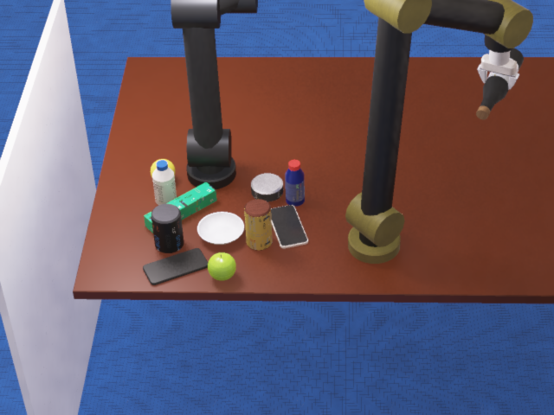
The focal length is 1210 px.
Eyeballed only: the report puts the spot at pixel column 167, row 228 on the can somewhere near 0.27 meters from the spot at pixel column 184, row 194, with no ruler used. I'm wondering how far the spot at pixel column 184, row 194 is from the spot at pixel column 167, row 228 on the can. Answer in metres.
0.19 meters
